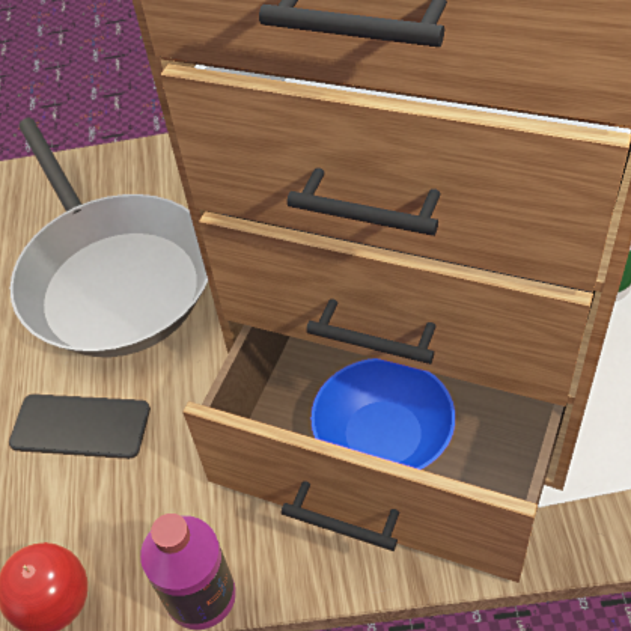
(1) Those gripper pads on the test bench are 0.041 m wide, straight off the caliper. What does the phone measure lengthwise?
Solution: 0.142 m
